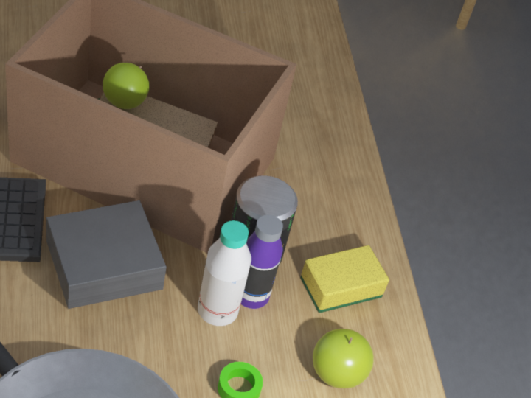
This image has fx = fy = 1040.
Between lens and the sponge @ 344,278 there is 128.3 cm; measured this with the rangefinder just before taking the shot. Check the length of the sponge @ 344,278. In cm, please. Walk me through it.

Distance from the camera: about 128.3 cm (your figure)
Endpoints: (306, 288), (383, 268)
Apparent span = sqrt((383 - 306)^2 + (288 - 268)^2) = 80 px
Physical span = distance from the camera * apparent span / focal length = 128.3 * 80 / 1040 = 9.9 cm
